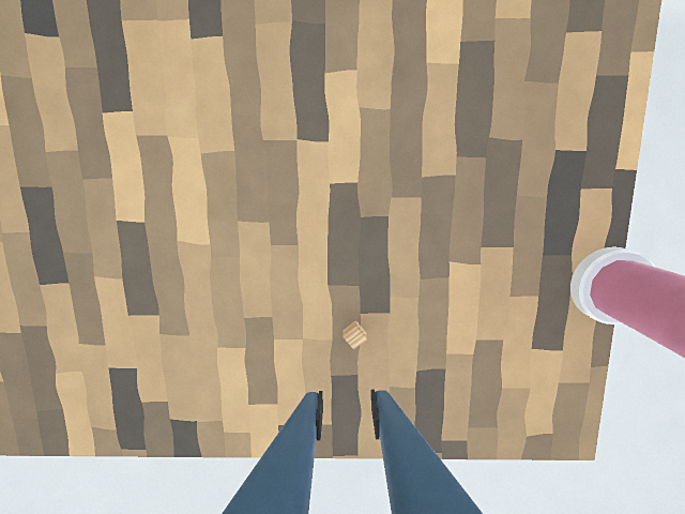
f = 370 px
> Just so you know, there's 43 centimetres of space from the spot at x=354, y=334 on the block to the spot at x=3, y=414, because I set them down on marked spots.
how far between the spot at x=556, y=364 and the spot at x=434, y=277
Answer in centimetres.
17 centimeters
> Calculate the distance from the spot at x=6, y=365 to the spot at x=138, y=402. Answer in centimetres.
15.5 centimeters
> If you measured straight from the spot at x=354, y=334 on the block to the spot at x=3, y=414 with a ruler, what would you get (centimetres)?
43 centimeters
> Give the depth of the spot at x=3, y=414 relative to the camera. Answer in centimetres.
43.6 centimeters
